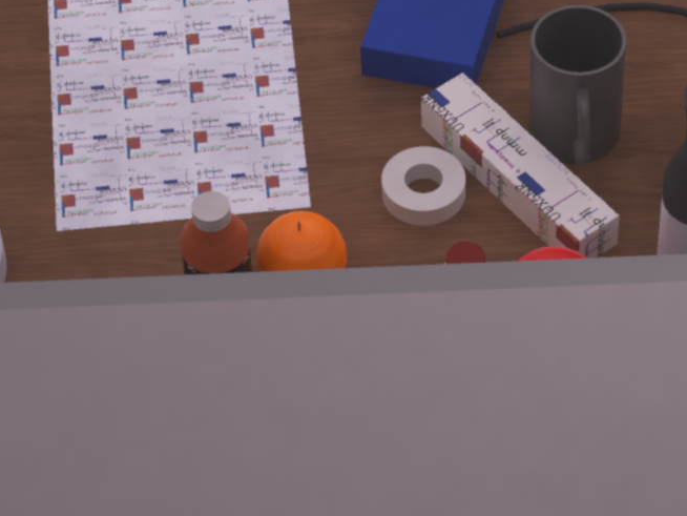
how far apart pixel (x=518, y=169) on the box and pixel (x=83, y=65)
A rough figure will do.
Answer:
40cm.
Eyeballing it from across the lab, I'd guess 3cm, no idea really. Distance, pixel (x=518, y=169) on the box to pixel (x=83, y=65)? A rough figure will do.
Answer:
40cm.
